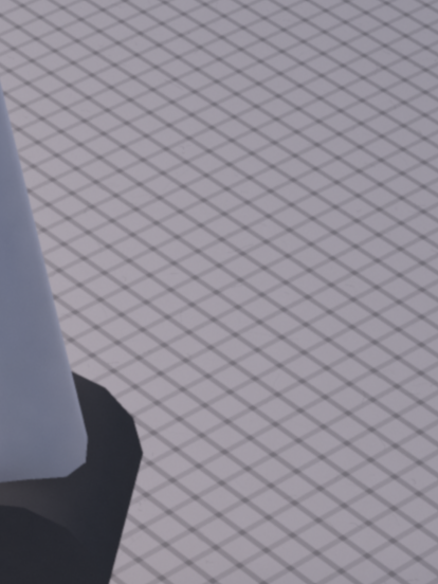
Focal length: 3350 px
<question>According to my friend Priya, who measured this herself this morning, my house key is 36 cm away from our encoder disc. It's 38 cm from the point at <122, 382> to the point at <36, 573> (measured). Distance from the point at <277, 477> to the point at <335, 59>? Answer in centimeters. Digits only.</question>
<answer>47</answer>
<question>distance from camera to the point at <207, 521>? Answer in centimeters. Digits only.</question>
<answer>196</answer>
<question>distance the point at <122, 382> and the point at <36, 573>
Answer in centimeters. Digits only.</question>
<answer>38</answer>
